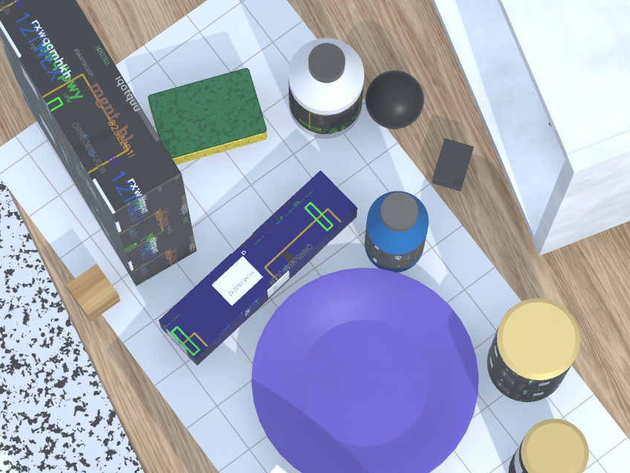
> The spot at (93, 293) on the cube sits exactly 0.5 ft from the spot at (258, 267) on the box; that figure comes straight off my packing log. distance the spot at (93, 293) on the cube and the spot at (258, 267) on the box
It's 0.5 ft, as stated.
